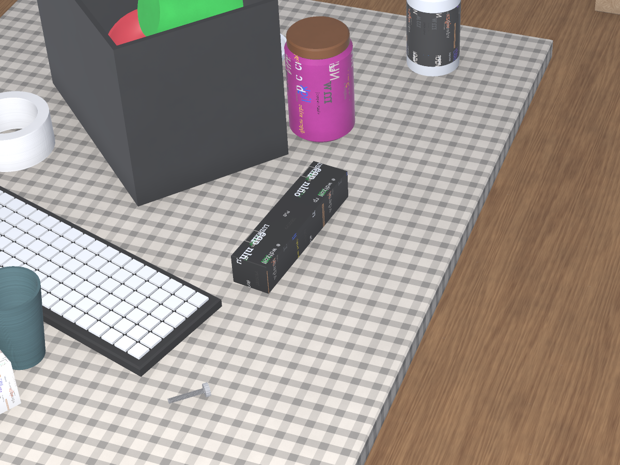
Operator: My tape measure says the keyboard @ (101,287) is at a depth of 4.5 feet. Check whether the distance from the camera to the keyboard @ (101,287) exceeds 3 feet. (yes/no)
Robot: Yes
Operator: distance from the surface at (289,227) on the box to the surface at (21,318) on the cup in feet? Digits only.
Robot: 0.9
